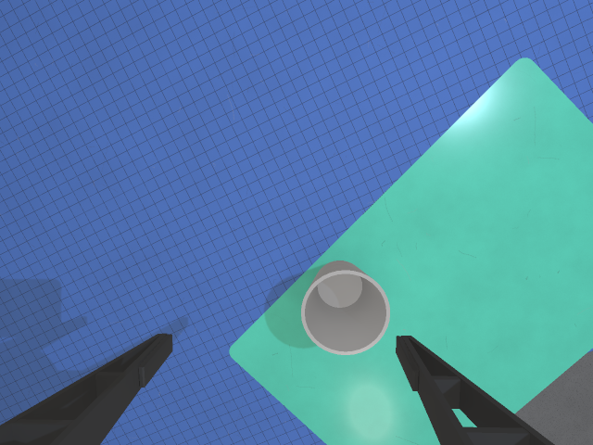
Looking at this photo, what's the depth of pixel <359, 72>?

Depth: 366 millimeters.

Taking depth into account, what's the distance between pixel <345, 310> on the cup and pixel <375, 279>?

42 millimeters or so.

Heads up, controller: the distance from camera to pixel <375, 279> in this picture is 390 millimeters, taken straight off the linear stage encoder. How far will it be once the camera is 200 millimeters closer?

That would be 190 millimeters.

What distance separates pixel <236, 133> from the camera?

The camera is 376 millimeters from pixel <236, 133>.

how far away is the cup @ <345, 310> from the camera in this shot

386 millimeters.

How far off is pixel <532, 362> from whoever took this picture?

It's 395 millimeters away.

